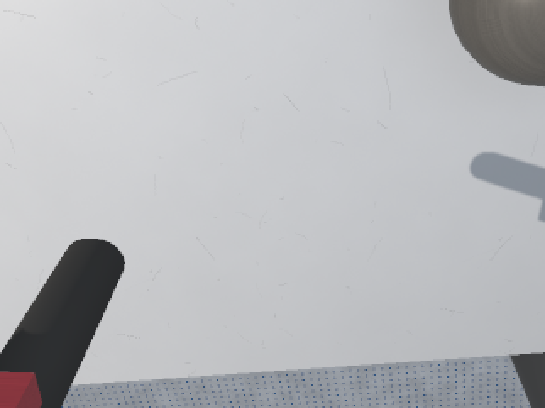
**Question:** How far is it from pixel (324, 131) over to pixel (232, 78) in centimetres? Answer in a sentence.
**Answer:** They're about 4.7 centimeters apart.

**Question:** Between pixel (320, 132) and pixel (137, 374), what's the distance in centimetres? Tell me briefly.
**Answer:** 18.4 centimeters or so.

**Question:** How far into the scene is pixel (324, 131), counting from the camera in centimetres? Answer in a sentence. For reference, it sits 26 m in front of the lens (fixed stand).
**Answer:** 26 m can't be right. It looks like about 25.8 centimeters.

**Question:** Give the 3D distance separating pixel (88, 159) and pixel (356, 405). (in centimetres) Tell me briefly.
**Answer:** Around 147.9 centimeters.

